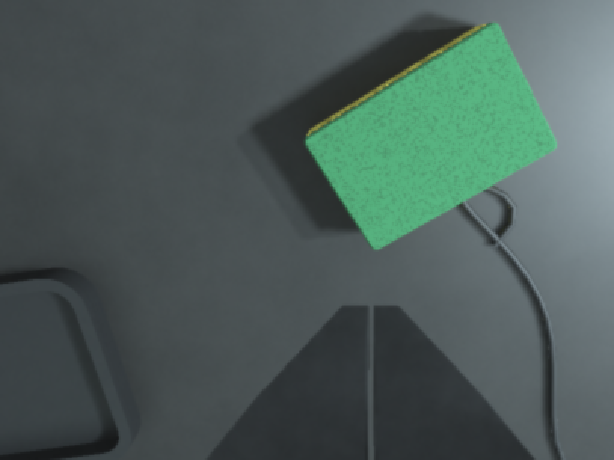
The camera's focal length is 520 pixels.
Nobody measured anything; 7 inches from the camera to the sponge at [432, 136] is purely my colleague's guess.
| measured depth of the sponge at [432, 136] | 9 inches |
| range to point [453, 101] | 8 inches |
